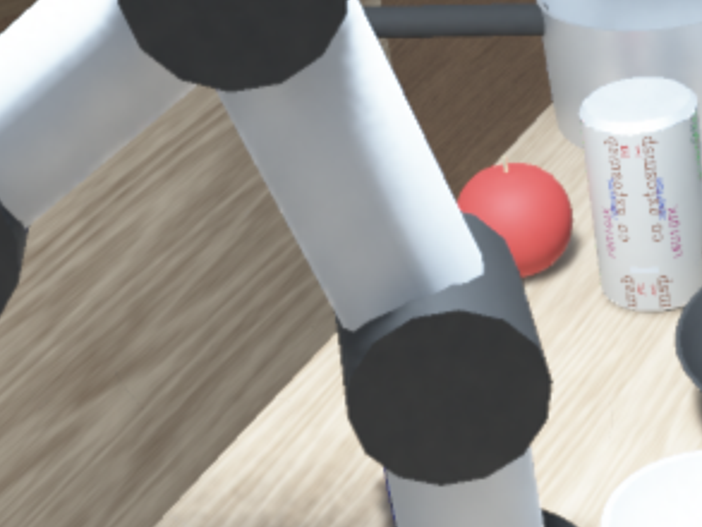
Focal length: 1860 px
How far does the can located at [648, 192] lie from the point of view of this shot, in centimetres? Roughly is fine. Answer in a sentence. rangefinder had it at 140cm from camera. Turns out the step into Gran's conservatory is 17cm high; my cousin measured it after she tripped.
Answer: The camera is 140cm from the can located at [648, 192].
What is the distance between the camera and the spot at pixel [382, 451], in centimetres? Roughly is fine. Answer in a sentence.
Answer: The depth is 103cm.
